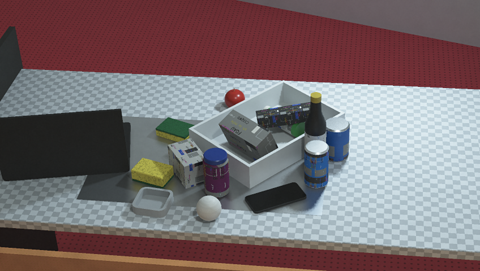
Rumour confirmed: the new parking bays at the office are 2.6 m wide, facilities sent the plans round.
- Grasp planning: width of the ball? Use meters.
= 0.06
